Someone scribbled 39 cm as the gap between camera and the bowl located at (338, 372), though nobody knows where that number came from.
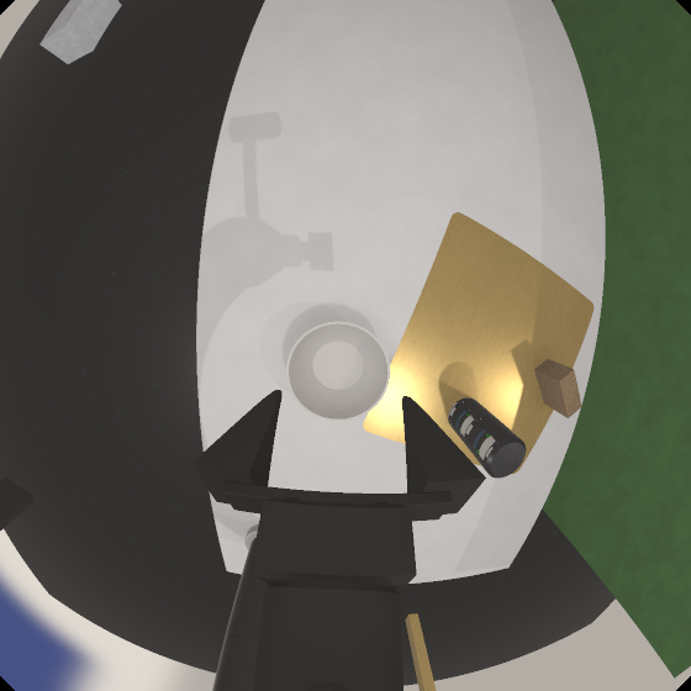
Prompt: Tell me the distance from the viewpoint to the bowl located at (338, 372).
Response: Around 38.4 cm

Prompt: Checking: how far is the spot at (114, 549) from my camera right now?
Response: Around 132.3 cm

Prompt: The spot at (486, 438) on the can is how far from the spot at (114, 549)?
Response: Around 251.7 cm

